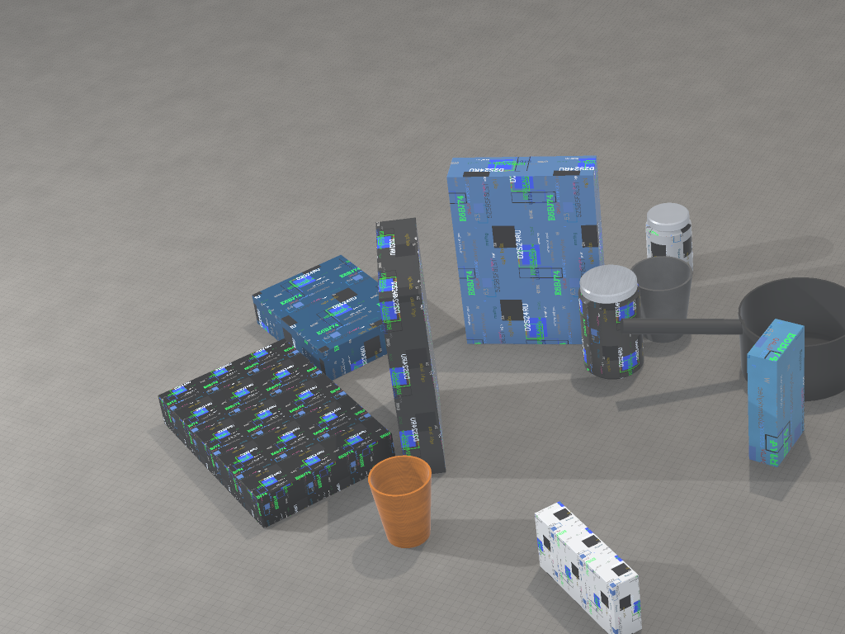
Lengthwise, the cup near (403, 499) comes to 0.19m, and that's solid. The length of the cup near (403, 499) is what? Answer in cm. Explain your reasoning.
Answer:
Real size = 19.0 cm, as given
So the length is 19.0 cm.
